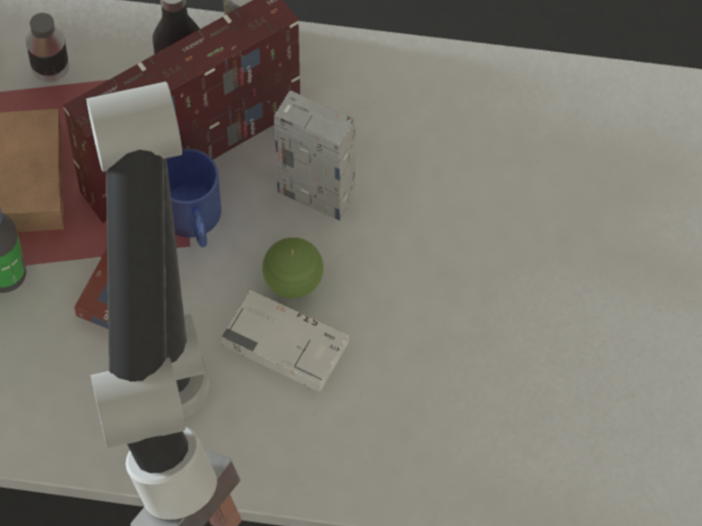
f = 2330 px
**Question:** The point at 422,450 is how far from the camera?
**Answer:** 2.69m

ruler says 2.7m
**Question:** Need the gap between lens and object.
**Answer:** 2.7m

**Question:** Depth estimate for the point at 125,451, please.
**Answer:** 2.7m

